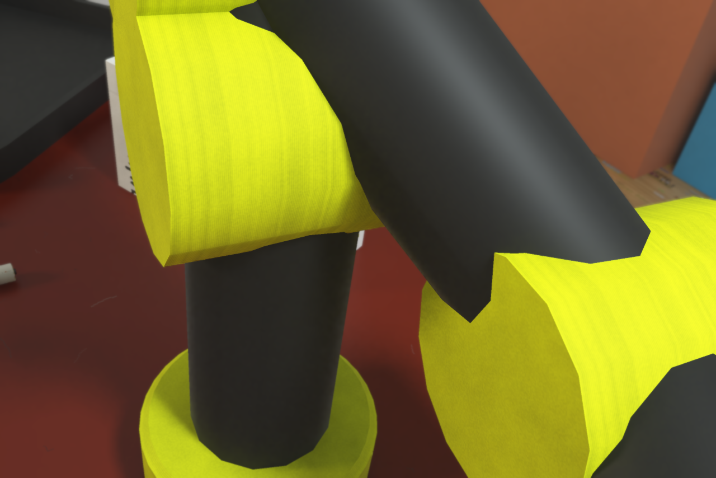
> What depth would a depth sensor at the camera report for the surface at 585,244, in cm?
18.9 cm
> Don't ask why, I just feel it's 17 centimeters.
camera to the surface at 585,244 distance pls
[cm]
18.9 cm
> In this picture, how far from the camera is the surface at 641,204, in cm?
196.5 cm
